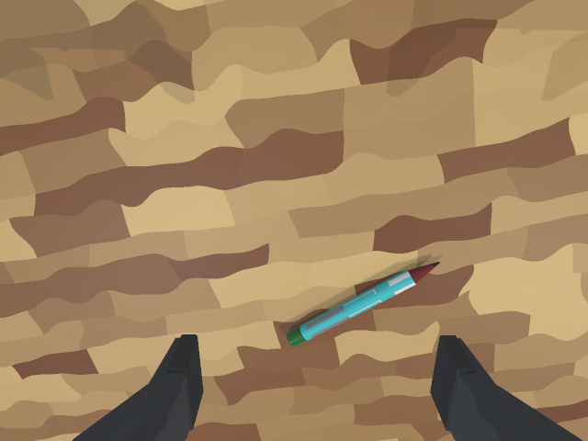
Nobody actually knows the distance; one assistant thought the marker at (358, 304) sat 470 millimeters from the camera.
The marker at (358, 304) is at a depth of 289 millimeters.
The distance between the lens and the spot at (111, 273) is 303 millimeters.
